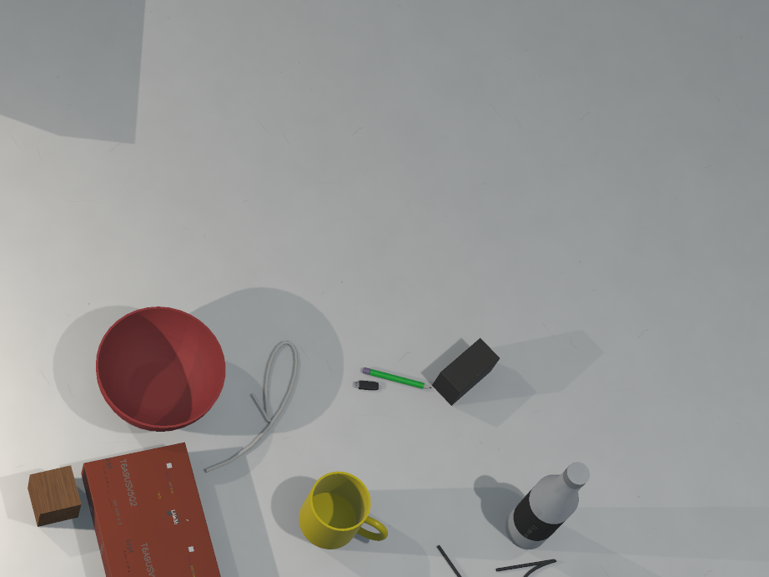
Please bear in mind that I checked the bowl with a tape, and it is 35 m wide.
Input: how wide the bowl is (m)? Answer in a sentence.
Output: It looks closer to 0.17 m, so I'd double-check that 35 m.
